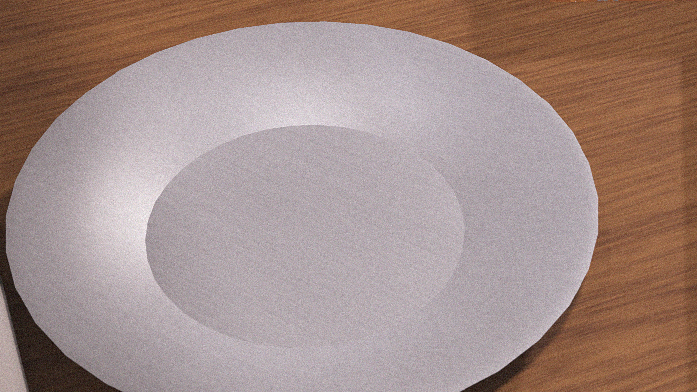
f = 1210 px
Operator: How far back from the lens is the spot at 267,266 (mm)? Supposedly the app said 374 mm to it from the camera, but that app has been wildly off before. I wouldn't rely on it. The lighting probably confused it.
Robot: 303 mm
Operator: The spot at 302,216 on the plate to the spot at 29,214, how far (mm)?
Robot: 69 mm
